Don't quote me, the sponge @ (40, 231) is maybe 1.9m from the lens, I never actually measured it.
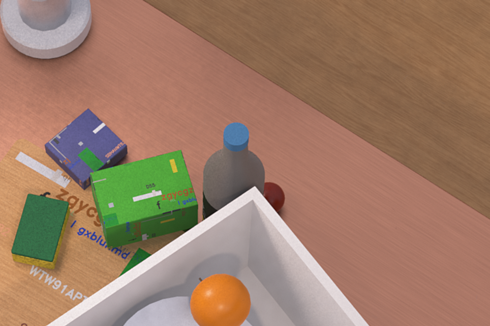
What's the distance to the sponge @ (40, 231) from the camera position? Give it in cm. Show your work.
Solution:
Real span ≈ 6.0 cm
Edge pixels: (18, 225), (62, 237)
Span in pixels = √((62 − 18)² + (237 − 225)²) = 46 px
Focal length ≈ 1870 px
Depth = focal length × real span ÷ span in pixels = 1870 × 6.0 ÷ 46 = 243.9 cm
